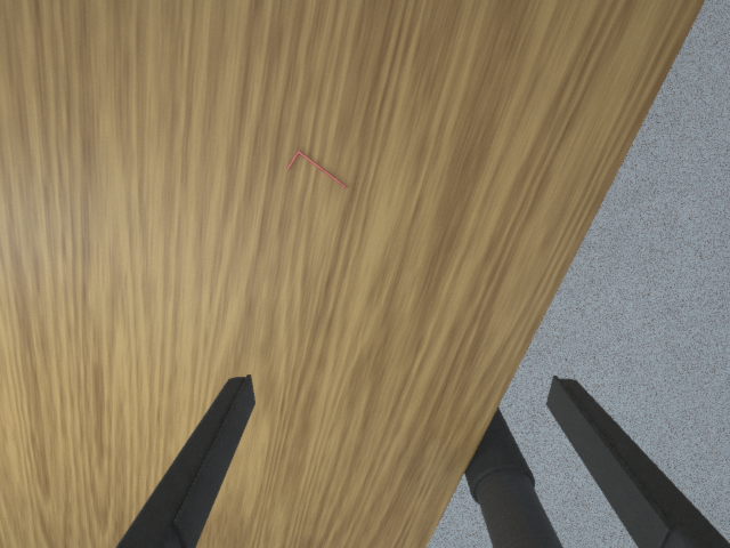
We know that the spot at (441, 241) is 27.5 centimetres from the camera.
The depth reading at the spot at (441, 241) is 27.5 centimetres.
